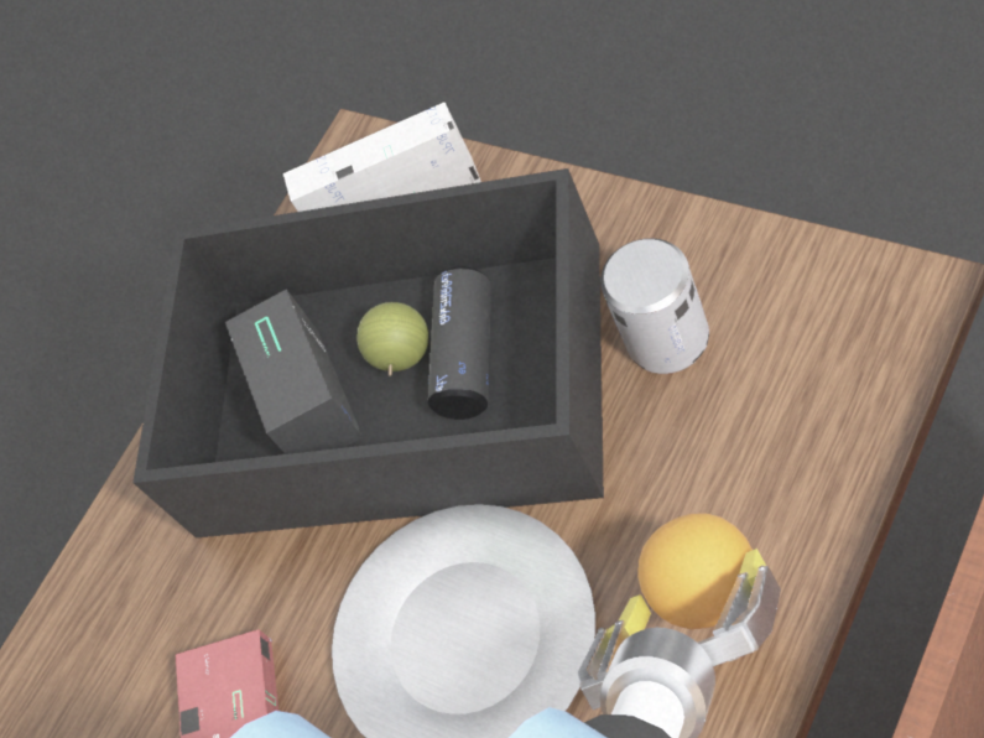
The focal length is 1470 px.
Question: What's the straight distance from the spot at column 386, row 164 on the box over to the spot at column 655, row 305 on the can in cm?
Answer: 33.7

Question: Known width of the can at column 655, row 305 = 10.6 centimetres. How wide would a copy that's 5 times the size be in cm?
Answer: 53

